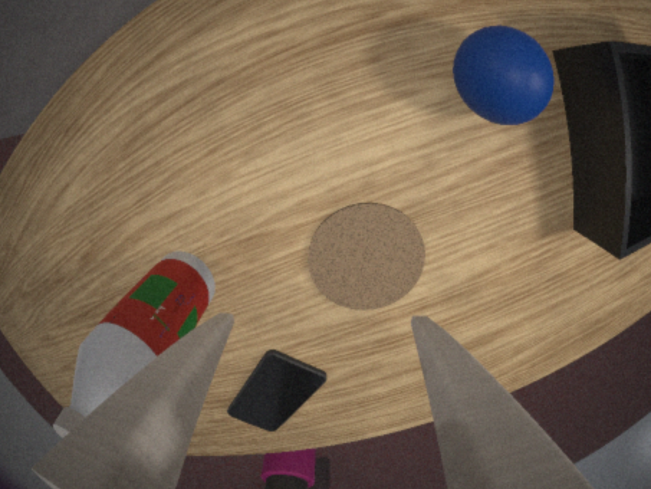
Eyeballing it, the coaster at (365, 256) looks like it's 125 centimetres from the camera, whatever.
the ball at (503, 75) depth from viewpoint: 12 centimetres.
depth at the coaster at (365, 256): 22.9 centimetres.
